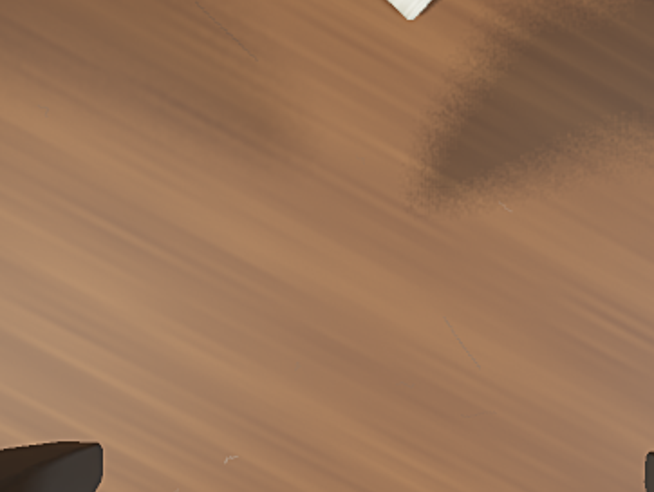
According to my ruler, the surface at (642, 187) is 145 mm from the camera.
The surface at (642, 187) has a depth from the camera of 145 mm.
